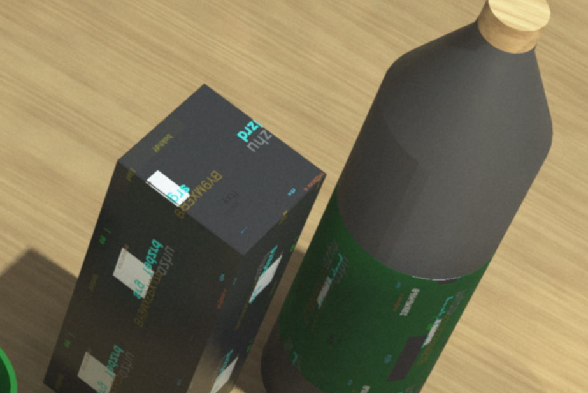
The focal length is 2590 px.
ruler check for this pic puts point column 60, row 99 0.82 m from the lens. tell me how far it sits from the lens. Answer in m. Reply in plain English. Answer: The stated value is 0.82 m.
